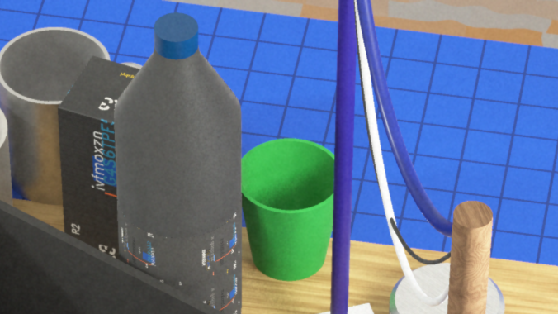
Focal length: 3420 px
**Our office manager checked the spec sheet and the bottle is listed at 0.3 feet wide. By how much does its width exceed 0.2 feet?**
0.1 feet

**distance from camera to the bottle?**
roughly 8.1 feet

